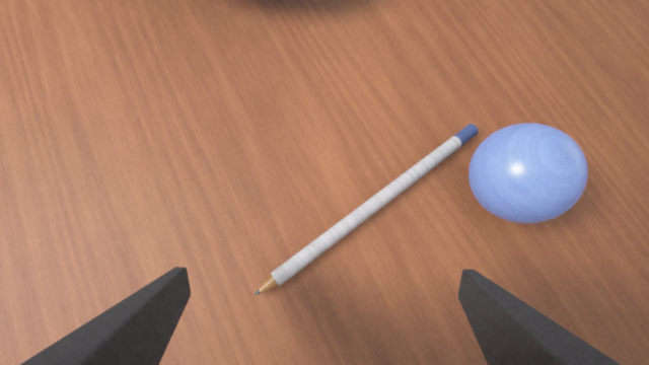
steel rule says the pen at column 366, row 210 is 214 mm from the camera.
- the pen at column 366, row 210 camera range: 214 mm
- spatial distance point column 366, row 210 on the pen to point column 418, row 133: 81 mm
